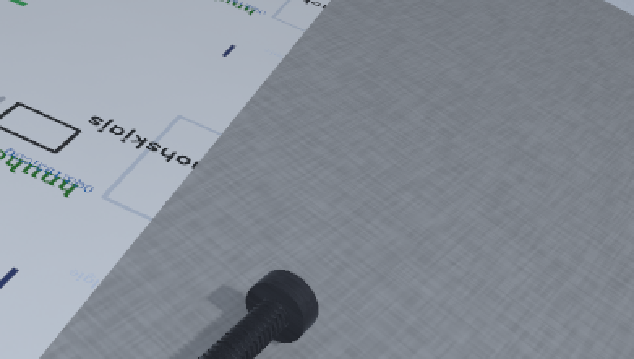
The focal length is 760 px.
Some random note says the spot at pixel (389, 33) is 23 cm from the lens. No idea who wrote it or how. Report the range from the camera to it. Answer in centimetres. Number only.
31
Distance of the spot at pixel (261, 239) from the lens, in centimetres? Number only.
19
